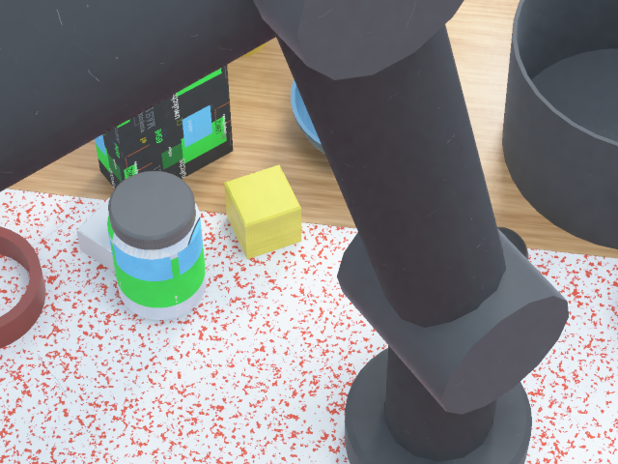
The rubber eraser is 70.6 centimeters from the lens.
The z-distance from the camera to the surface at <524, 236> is 118.3 centimeters.
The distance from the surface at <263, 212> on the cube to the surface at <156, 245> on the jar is 10.2 centimeters.
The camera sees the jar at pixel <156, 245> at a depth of 107.1 centimeters.
